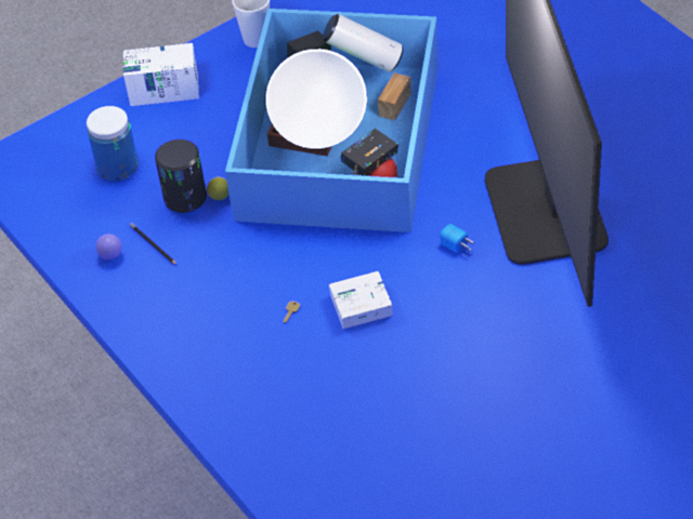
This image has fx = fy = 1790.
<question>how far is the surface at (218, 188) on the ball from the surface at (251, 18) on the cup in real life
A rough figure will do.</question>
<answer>Approximately 0.4m.</answer>
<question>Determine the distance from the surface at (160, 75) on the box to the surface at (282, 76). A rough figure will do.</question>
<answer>Approximately 0.3m.</answer>
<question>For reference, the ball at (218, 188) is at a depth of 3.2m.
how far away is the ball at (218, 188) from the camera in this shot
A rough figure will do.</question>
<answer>3.2m.</answer>
